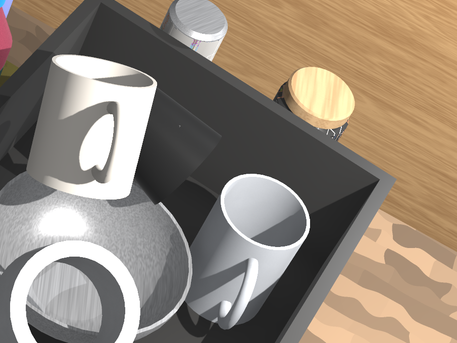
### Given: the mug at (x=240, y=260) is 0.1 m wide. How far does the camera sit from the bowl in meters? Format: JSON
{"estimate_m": 1.84}

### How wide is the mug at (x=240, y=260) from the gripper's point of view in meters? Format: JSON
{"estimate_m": 0.1}

